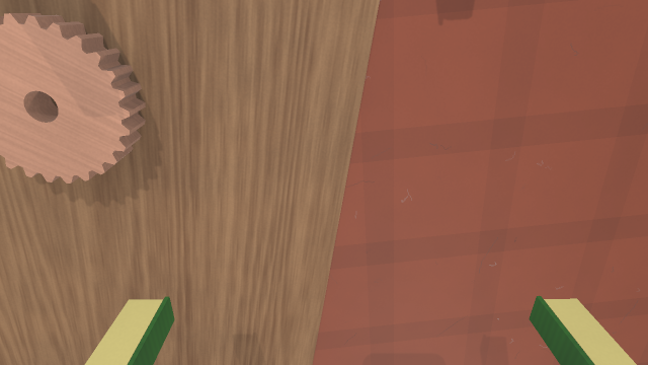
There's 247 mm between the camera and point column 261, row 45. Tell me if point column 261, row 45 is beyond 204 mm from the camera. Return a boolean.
true
